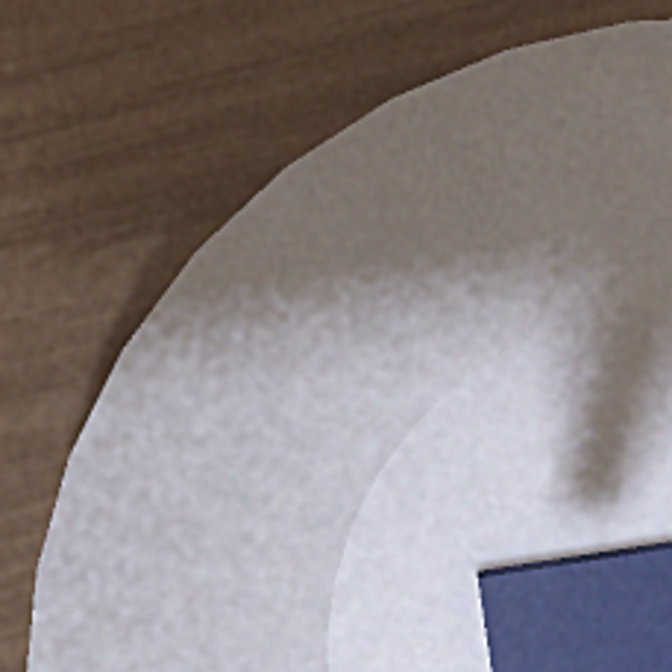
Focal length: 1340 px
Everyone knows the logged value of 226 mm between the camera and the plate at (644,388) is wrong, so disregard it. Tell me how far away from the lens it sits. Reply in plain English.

Along the camera's viewing axis, the plate at (644,388) is 224 mm out.

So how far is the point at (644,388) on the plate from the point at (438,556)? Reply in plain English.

The distance from the point at (644,388) on the plate to the point at (438,556) is 45 mm.

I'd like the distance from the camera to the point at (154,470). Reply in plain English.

The depth of the point at (154,470) is 214 mm.

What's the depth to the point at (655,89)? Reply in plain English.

The distance from the camera to the point at (655,89) is 199 mm.

